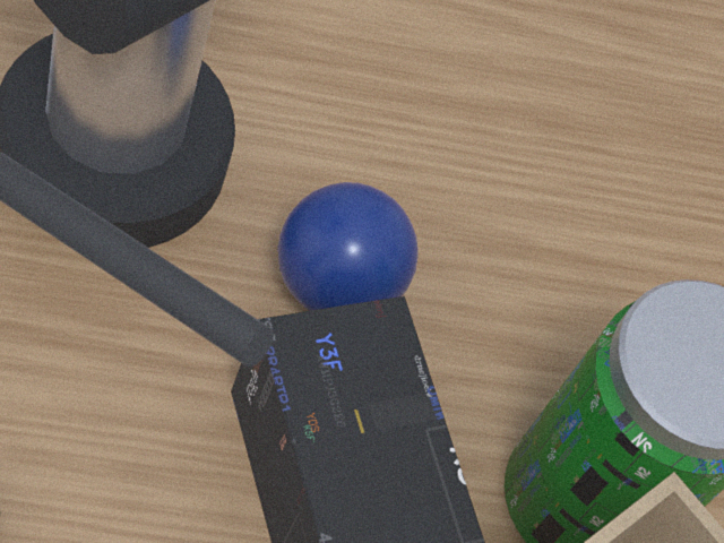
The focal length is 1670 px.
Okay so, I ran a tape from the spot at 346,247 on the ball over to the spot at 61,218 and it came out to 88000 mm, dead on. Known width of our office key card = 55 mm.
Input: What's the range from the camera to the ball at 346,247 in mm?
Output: 761 mm
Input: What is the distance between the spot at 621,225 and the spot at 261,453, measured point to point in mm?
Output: 250 mm
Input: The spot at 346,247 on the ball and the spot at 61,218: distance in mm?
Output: That 88000 mm doesn't fit this picture. I'd estimate 384 mm.
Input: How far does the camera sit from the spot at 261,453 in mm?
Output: 743 mm
